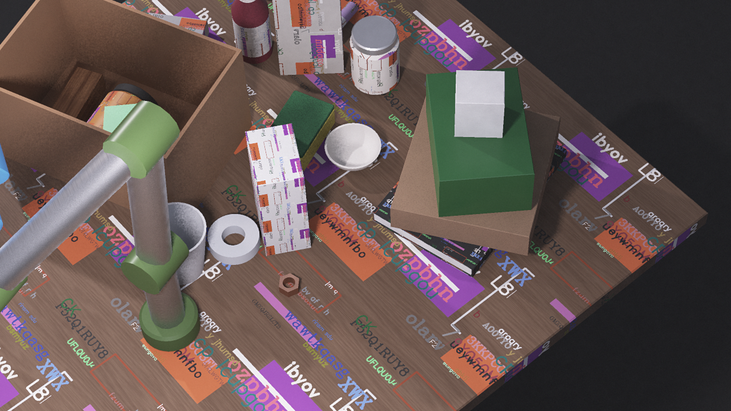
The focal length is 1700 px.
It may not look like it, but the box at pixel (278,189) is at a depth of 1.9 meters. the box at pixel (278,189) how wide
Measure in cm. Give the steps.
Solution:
Distance from the camera = 190.0 cm (as stated)
Edges: (254, 193), (304, 185)
Size in pixels = √((304 - 254)² + (193 - 185)²) = 51 px
Actual size = distance from the camera × size in pixels / focal length = 190.0 × 51 / 1700 = 5.7 cm
